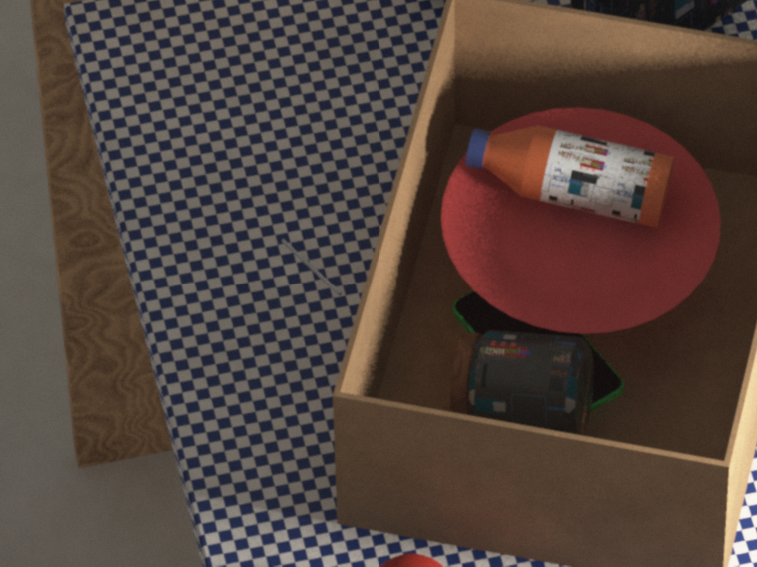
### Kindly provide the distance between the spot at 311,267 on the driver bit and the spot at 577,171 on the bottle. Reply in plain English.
About 0.24m.

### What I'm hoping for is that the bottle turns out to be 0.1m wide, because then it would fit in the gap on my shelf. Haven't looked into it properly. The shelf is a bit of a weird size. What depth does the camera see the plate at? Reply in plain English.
Approximately 4.52m.

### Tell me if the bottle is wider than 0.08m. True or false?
False

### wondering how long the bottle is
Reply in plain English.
It measures roughly 0.16m.

